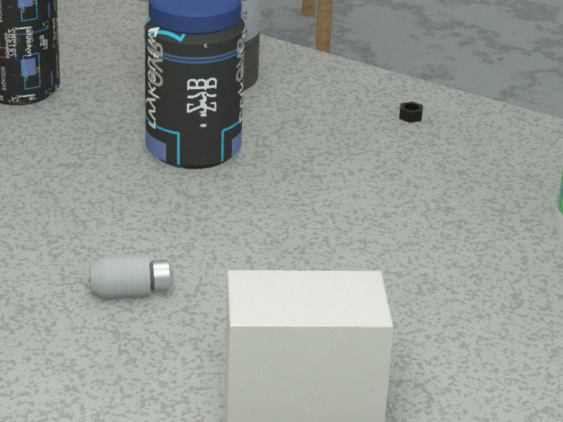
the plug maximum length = 4.8 cm.
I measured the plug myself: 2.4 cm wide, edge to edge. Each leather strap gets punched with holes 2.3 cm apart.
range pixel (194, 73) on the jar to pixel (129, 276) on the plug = 17.3 cm.
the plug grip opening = 2.4 cm.
